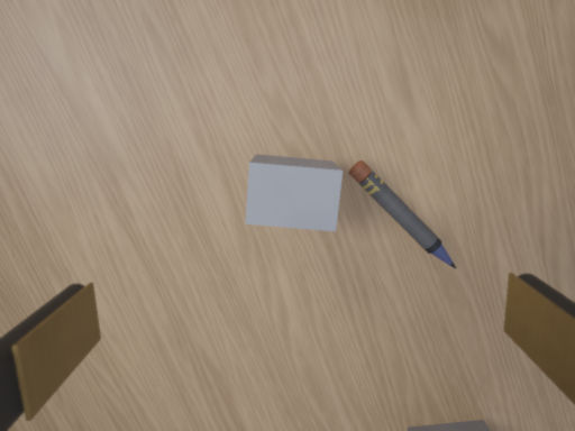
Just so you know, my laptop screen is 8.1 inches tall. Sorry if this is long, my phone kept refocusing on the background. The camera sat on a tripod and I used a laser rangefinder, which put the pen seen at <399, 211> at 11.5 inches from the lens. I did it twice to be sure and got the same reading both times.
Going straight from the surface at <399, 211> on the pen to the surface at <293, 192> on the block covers 3.3 inches.
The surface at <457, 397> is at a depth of 13.3 inches.
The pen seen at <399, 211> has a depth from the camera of 11.5 inches.
